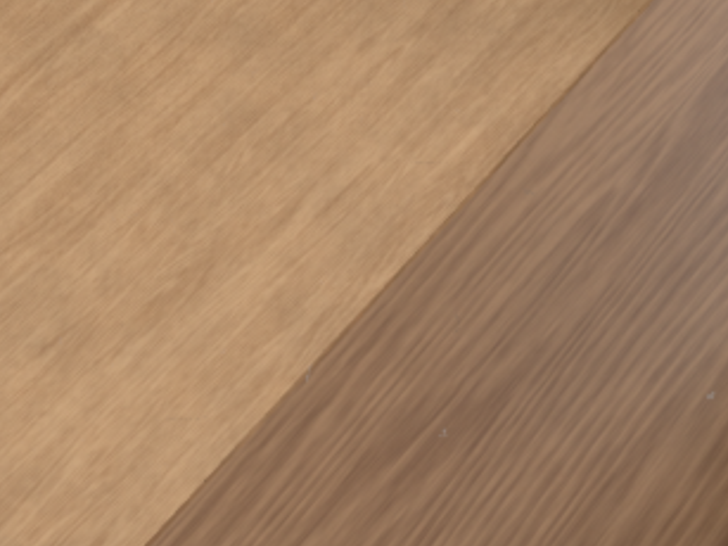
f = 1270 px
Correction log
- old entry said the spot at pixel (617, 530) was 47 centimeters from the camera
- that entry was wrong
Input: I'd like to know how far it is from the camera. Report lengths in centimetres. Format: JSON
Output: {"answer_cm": 33.8}
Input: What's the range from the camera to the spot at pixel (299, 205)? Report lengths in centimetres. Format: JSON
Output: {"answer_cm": 123.4}
